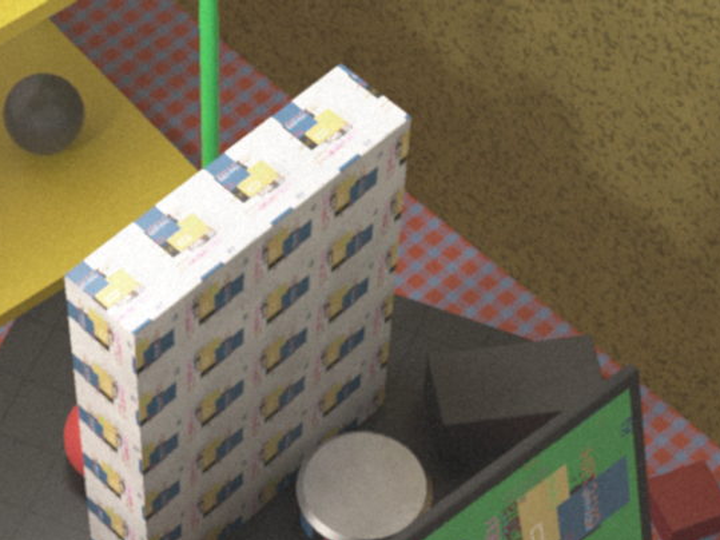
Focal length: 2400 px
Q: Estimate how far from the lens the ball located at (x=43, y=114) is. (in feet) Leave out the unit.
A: 5.3
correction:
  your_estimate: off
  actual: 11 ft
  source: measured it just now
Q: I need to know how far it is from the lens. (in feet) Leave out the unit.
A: 11
